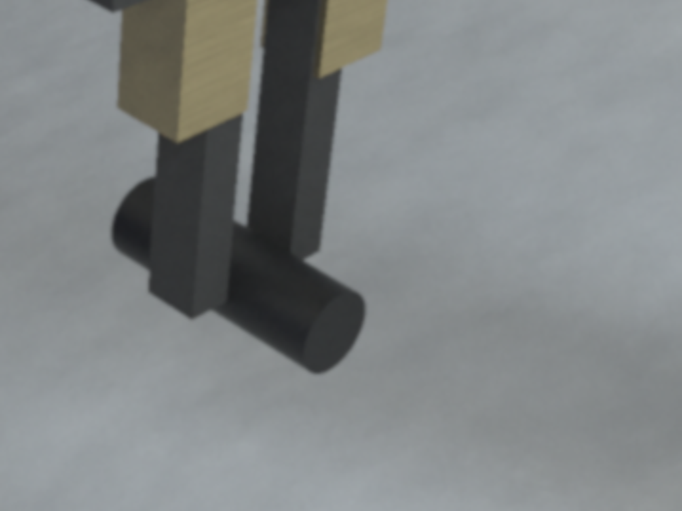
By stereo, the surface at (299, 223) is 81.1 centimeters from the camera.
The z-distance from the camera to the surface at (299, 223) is 81.1 centimeters.
